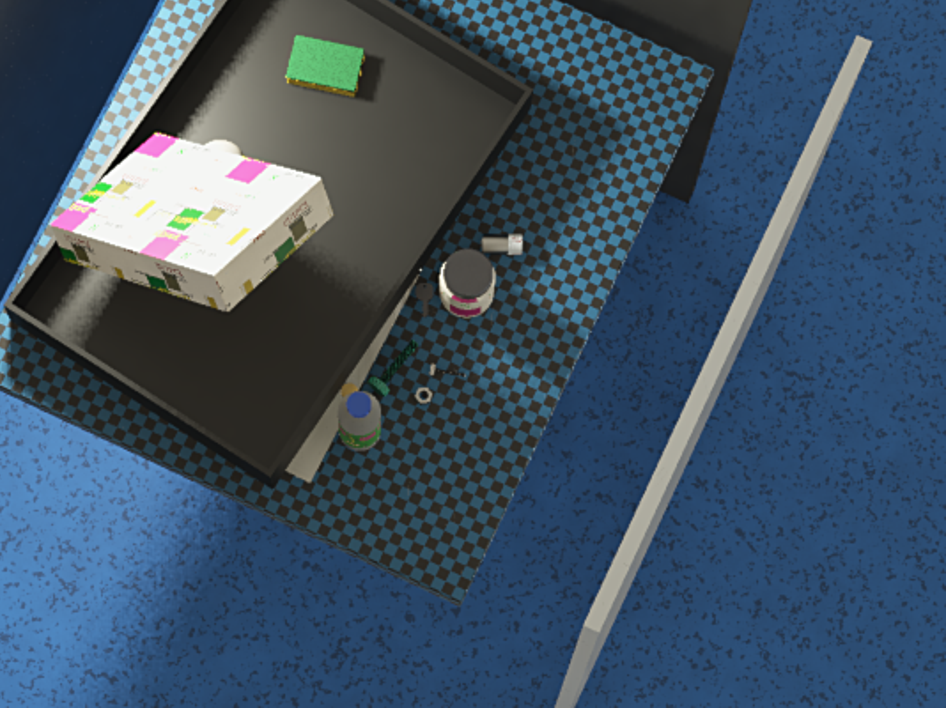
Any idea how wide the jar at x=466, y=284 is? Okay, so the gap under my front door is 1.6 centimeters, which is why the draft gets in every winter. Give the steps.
Distance ~ 401.2 cm
Endpoints: (442, 279), (493, 285)
Size in pixels = sqrt((493 - 442)**2 + (285 - 279)**2) = 51 px
Focal length ~ 3230 px
Physical size = distance * size in pixels / focal length = 401.2 * 51 / 3230 = 6.3 cm
